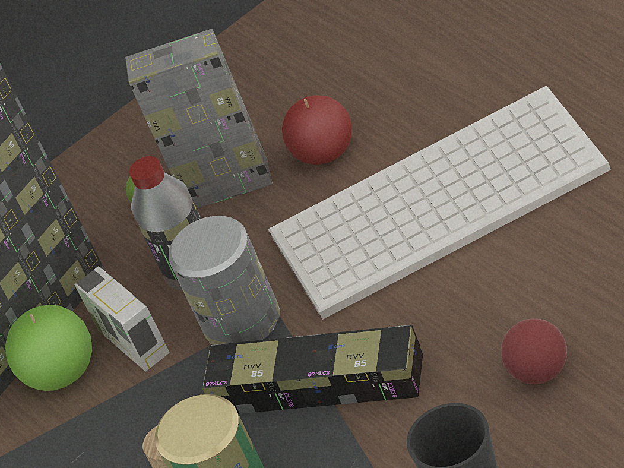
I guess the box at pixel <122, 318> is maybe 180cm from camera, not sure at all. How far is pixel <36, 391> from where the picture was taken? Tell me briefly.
About 236cm.
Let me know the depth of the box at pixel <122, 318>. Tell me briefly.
Approximately 230cm.
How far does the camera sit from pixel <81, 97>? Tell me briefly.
About 271cm from the camera.
